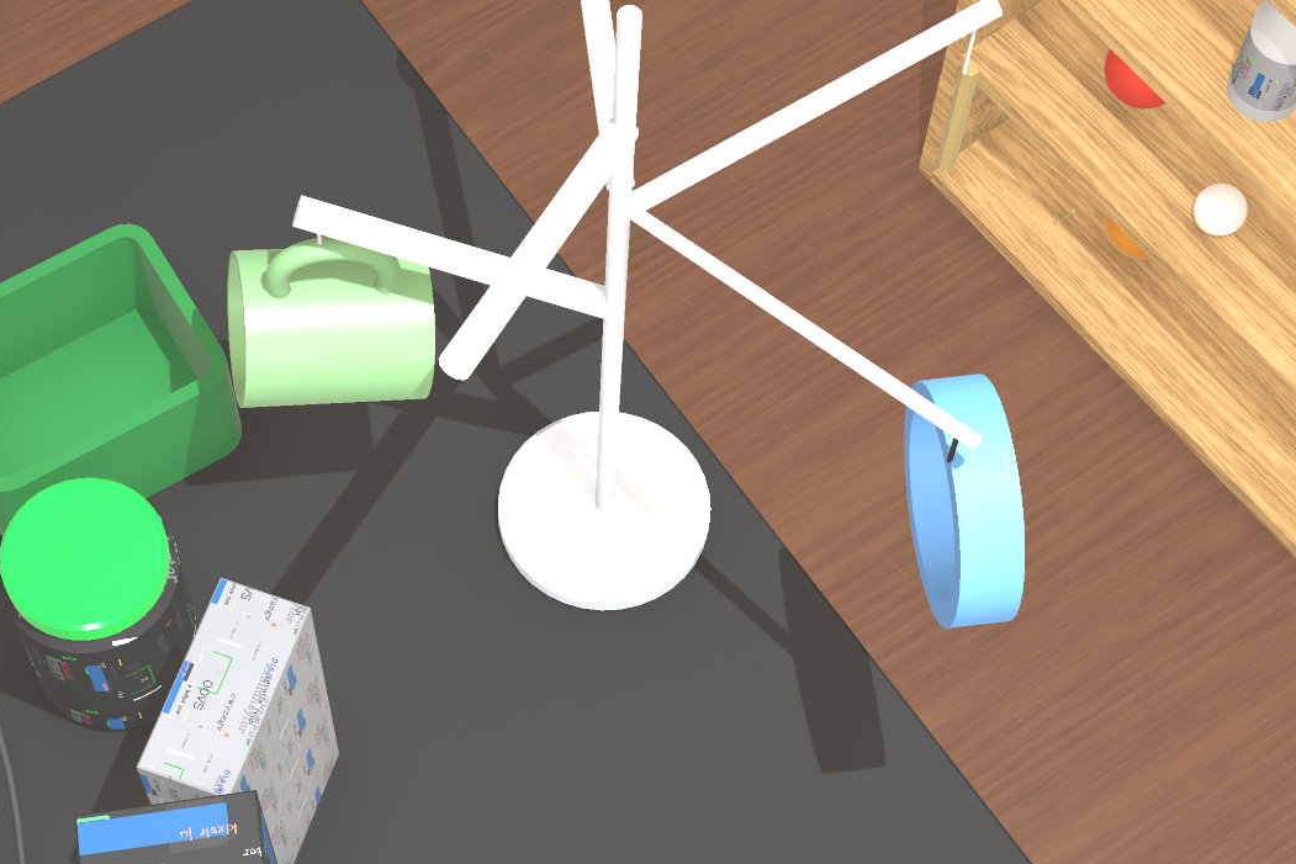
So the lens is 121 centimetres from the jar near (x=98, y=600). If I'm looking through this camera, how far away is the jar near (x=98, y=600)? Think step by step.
Depth = 121.0 cm, as given
No estimate is needed, so the answer is 121.0 cm.
